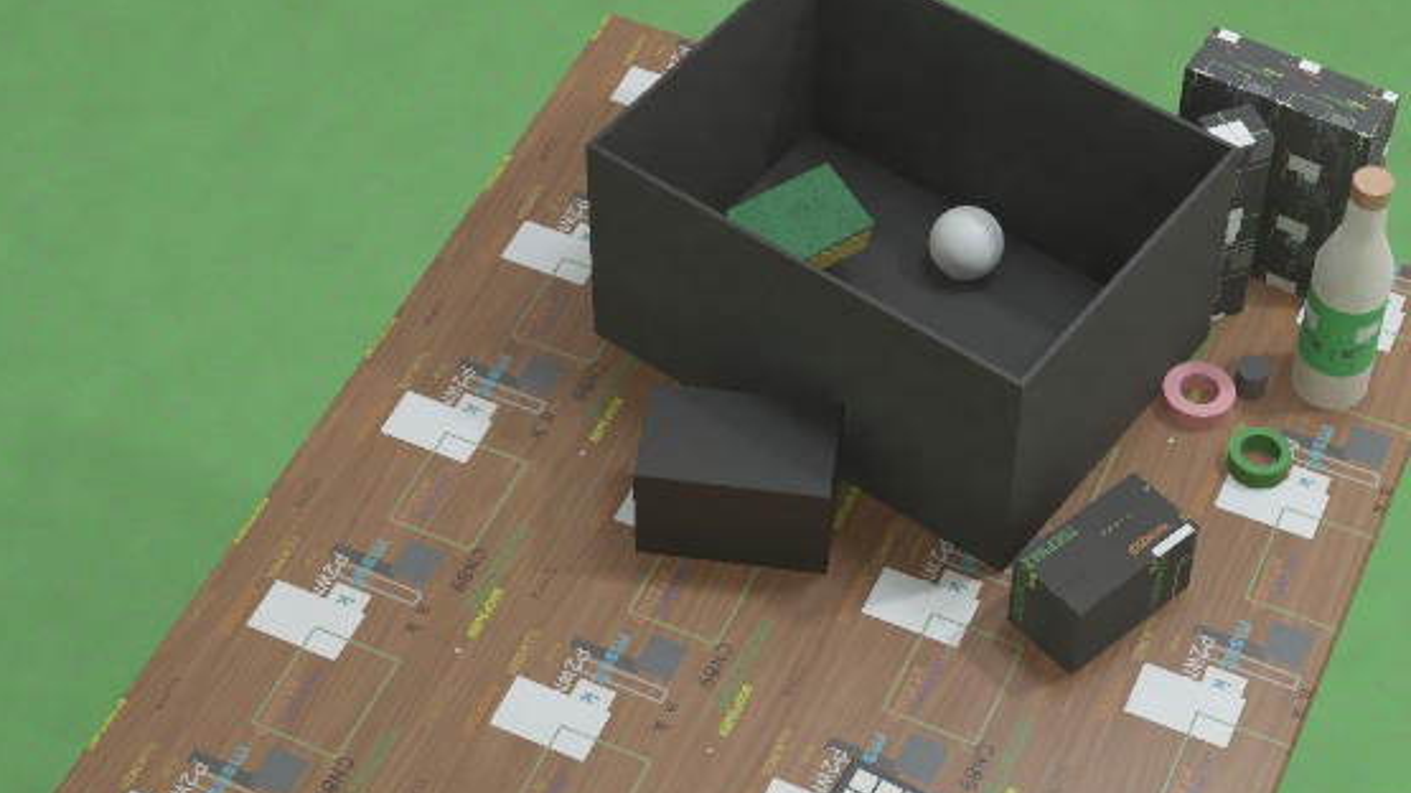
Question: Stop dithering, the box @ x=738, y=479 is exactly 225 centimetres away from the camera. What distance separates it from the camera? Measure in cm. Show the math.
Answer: Distance from the camera = 225.0 cm (as stated)
No estimate is needed, so the answer is 225.0 cm.
